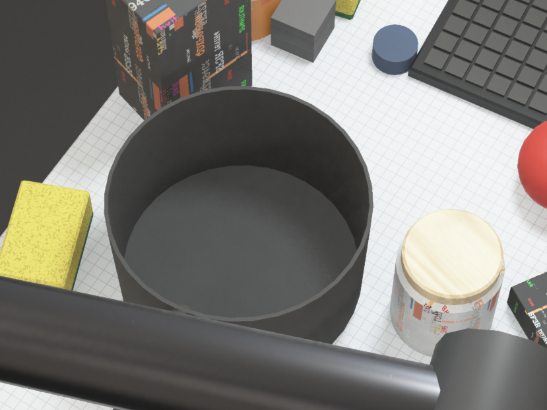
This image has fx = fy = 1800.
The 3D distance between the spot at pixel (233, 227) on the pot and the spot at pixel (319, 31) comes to 0.2 m.
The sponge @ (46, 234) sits 1.4 m from the camera.
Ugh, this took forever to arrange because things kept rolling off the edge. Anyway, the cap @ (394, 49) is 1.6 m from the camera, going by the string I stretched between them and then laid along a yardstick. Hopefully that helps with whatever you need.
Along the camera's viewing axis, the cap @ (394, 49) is 1.6 m out.
